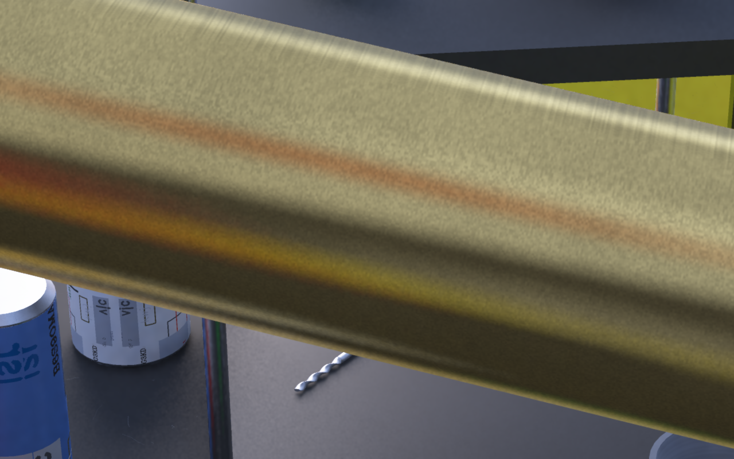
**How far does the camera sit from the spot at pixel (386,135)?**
approximately 453 mm

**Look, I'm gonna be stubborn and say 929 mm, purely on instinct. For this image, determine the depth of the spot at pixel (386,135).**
approximately 453 mm

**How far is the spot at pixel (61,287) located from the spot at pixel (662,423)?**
approximately 849 mm

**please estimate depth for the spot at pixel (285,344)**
approximately 1197 mm

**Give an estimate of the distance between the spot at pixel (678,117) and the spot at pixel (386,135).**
approximately 64 mm

